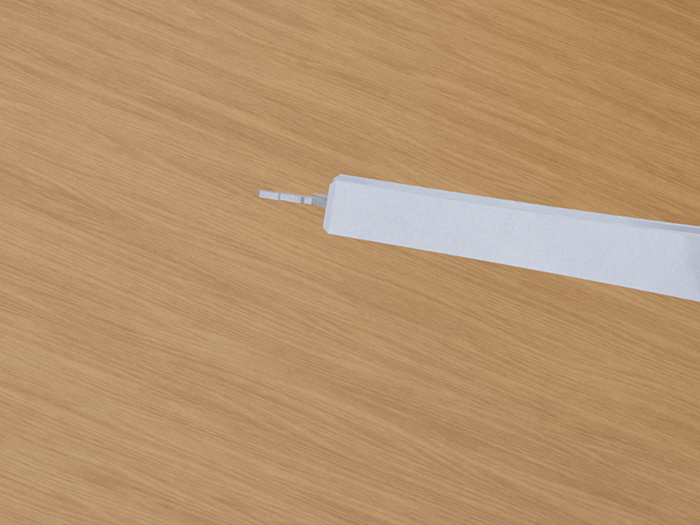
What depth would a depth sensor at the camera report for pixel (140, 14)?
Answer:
2289 mm.
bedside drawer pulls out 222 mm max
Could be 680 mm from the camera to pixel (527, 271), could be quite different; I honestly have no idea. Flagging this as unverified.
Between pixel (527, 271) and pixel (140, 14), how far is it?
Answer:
493 mm.
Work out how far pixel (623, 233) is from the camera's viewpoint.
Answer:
610 mm.
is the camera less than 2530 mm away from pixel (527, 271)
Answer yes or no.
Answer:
Yes.
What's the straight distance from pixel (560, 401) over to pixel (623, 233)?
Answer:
1499 mm.
